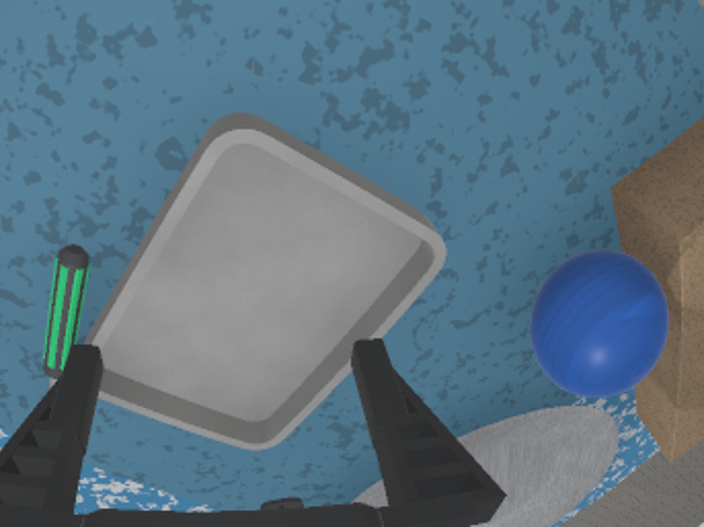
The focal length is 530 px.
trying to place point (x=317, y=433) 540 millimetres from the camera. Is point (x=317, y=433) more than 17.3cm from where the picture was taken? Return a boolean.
true
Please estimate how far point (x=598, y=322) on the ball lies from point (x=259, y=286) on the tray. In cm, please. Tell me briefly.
It comes to 13.7cm.
